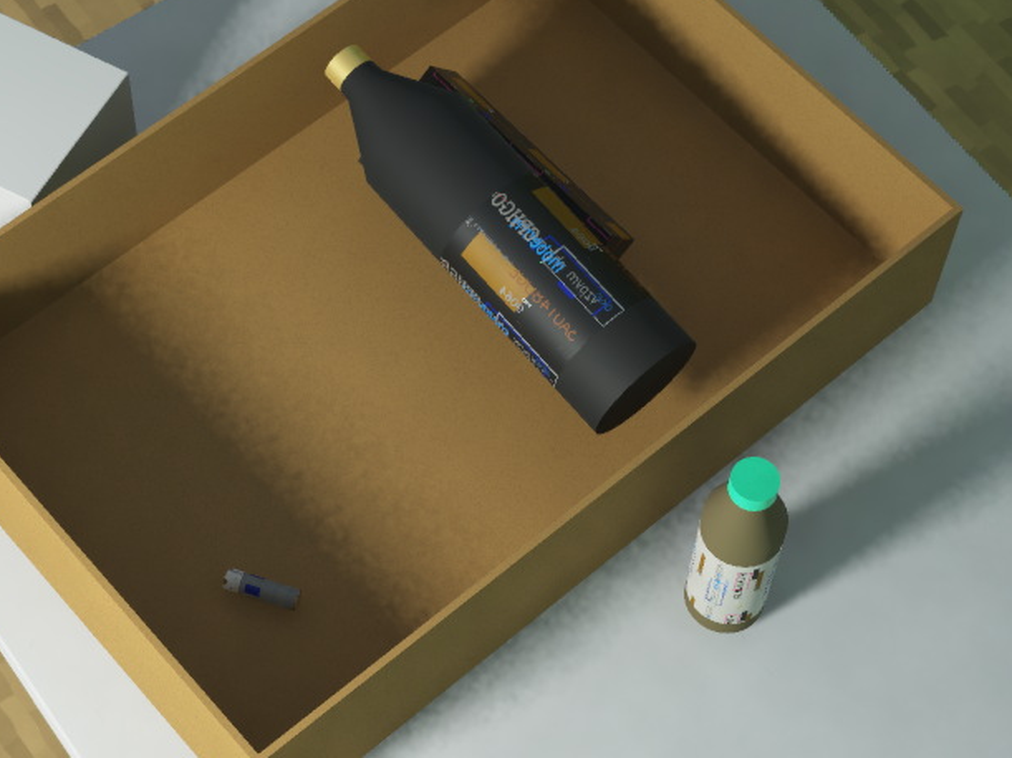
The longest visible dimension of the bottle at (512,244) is 32 cm.
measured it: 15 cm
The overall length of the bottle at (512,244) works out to 15 cm.
